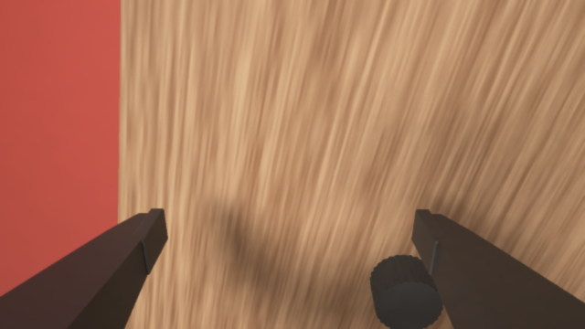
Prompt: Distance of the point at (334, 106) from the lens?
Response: about 166 mm

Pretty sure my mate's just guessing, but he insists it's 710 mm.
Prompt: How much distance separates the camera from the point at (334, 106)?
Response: about 166 mm

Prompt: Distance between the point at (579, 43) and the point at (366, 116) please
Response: about 87 mm

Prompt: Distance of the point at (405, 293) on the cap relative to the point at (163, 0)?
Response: about 168 mm

